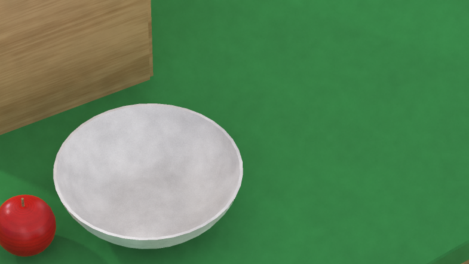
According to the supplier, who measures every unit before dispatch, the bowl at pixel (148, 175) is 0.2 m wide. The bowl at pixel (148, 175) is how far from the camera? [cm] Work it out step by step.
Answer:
True span ≈ 20.0 cm (as stated)
Endpoints: (53, 176), (242, 176)
Apparent span = 242 - 53 = 189 px
Focal length ≈ 2340 px
Depth = focal length × true span / apparent span = 2340 × 20.0 / 189 = 247.6 cm
